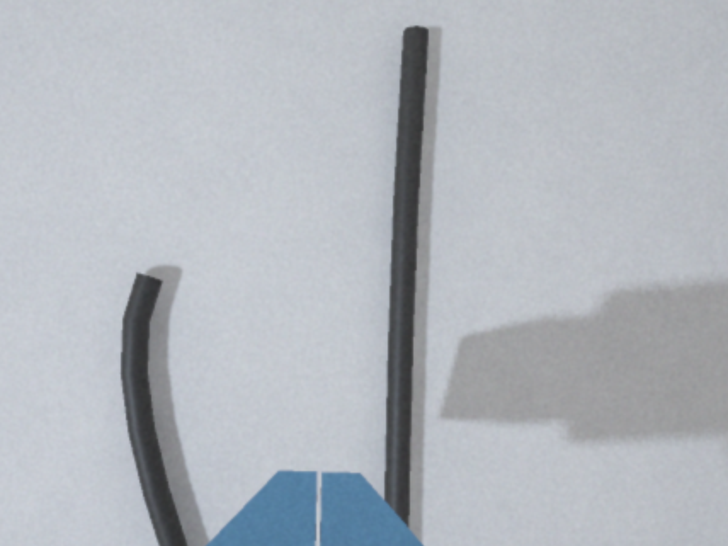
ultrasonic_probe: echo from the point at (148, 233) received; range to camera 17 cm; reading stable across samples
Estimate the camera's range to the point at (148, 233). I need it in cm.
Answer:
17
